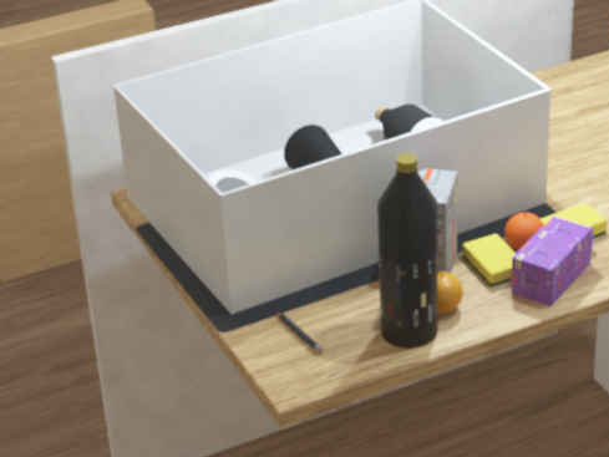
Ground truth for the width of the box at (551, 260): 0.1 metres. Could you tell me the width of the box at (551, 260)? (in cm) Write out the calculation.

True span = 10.0 cm, as given
There's nothing to calculate: the width is 10.0 cm.
